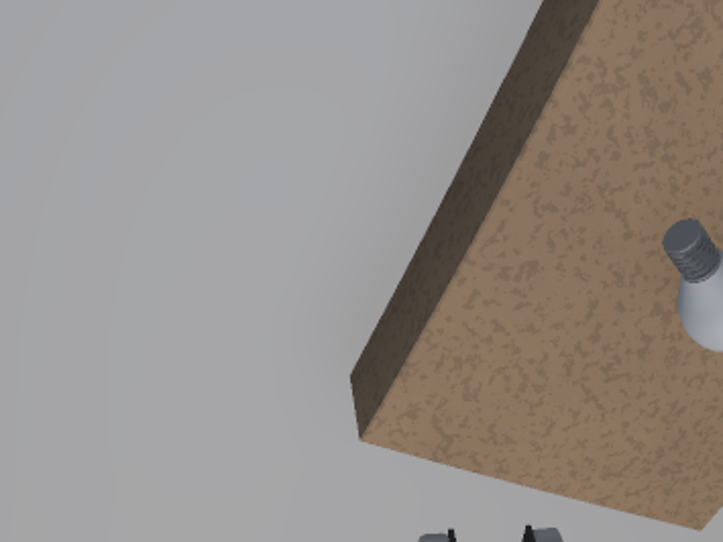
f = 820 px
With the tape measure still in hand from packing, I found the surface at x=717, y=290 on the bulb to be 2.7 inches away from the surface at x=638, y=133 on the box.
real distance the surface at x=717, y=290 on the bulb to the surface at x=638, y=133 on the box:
2.7 inches
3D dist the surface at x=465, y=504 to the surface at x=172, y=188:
9.9 inches
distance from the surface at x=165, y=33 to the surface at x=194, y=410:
7.6 inches
